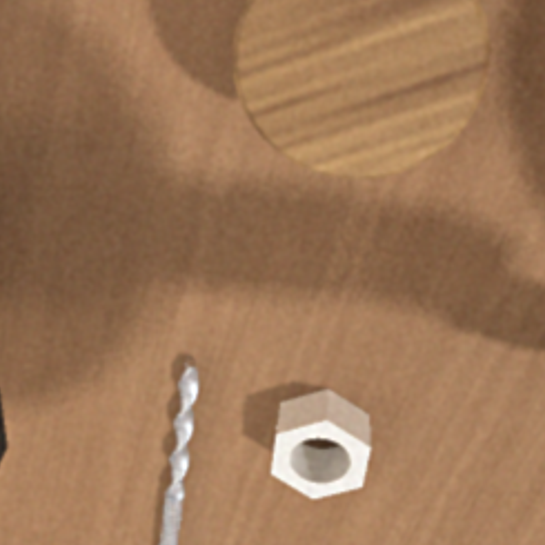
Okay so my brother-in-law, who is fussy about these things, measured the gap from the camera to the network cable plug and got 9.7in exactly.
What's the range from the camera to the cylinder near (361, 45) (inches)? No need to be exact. 4in
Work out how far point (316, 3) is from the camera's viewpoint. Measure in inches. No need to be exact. 3in
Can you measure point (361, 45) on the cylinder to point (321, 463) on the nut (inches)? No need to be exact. 3in
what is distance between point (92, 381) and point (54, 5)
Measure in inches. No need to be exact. 3in
